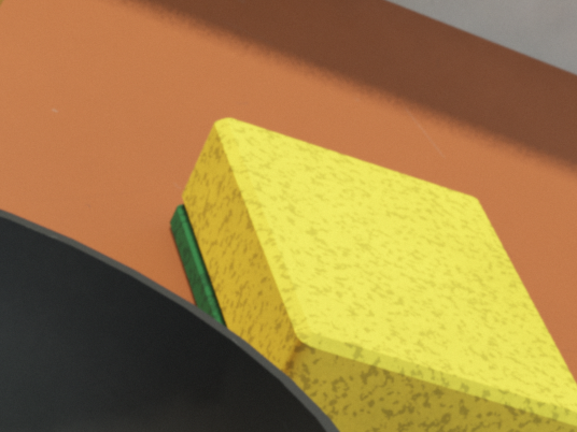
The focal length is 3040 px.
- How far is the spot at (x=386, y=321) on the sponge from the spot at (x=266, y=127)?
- Approx. 163 mm
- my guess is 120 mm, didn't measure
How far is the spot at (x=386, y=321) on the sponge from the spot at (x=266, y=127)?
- Approx. 163 mm
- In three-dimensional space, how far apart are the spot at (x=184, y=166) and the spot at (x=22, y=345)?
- Approx. 192 mm
